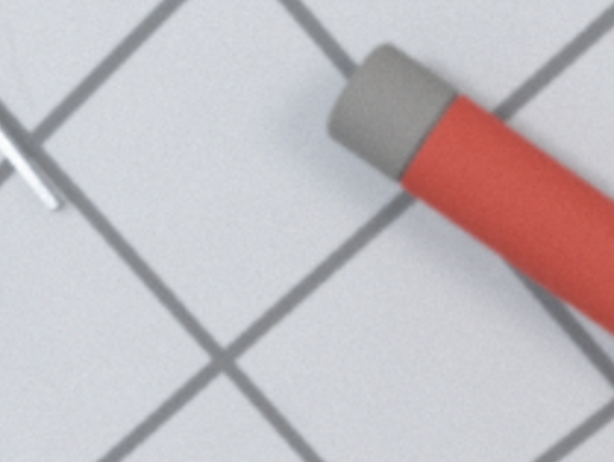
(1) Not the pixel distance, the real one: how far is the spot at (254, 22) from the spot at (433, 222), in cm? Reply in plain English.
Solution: About 4.6 centimeters.
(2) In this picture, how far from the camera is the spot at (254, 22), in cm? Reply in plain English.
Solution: 13.8 centimeters.
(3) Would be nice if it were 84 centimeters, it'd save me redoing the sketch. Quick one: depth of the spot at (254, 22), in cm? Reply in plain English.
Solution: I'd estimate 13.8 centimeters.
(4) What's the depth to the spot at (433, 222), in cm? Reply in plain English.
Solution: 13.4 centimeters, roughly.
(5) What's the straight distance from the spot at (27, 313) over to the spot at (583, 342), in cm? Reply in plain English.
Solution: Somewhere around 10.2 centimeters.
